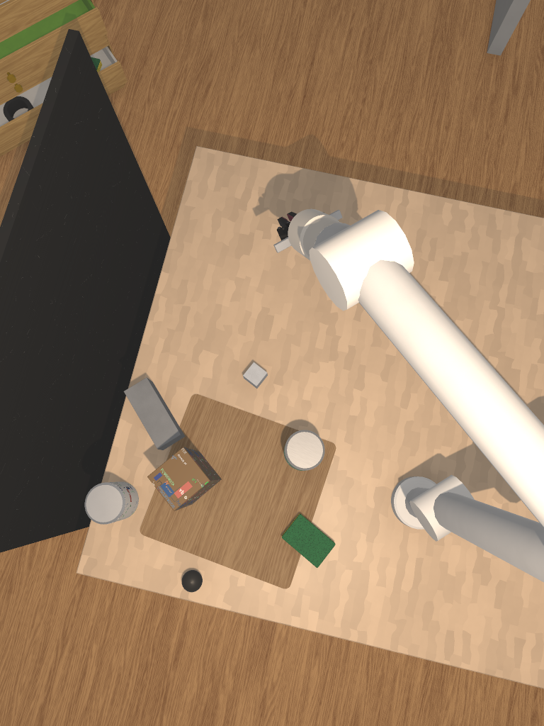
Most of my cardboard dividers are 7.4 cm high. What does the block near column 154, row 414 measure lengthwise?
13.9 cm
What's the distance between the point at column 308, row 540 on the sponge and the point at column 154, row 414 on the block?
38.5 cm
